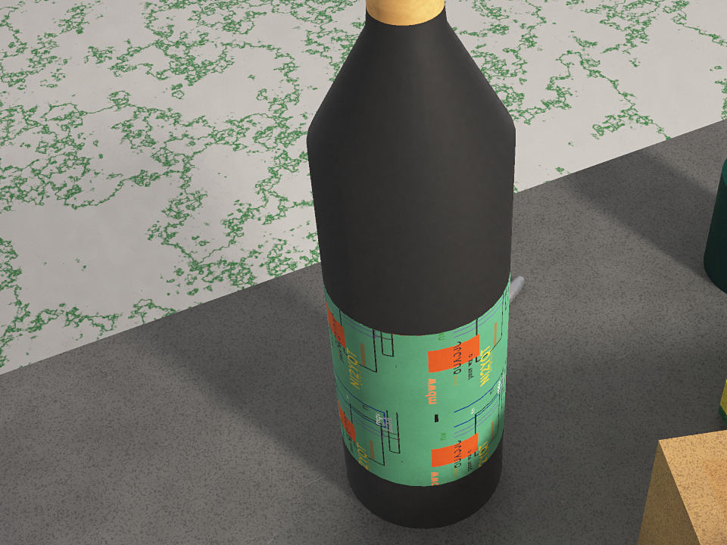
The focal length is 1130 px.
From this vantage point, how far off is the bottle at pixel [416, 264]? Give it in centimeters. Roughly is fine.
Roughly 47 centimeters.
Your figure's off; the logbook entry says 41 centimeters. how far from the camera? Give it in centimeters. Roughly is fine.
41 centimeters.
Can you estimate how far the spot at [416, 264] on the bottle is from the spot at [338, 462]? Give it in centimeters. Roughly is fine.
Roughly 18 centimeters.
